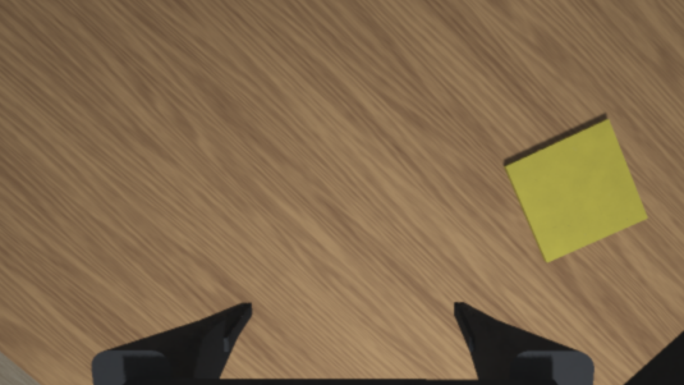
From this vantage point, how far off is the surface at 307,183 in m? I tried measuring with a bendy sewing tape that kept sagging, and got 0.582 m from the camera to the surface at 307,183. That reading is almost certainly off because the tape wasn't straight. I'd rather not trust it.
Around 0.419 m.
